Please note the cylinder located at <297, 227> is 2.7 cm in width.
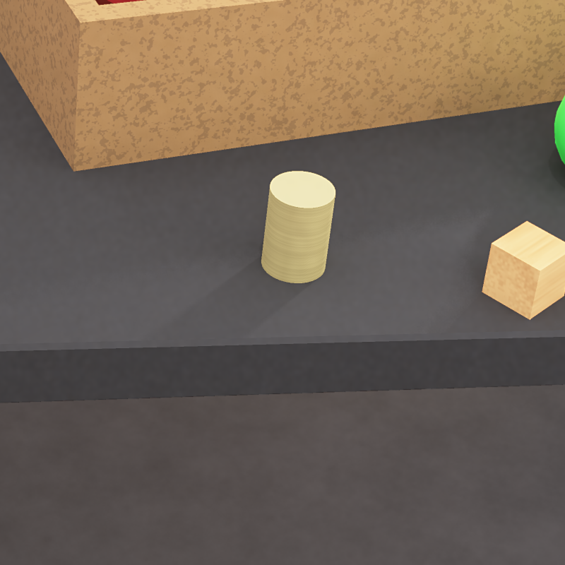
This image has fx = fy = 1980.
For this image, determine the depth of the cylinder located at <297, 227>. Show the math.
True size = 2.7 cm, as given
Edges: (266, 223), (329, 231)
Size in the image = √((329 - 266)² + (231 - 223)²) = 64 px
Distance = focal length × true size / size in the image = 1980 × 2.7 / 64 = 83.5 cm
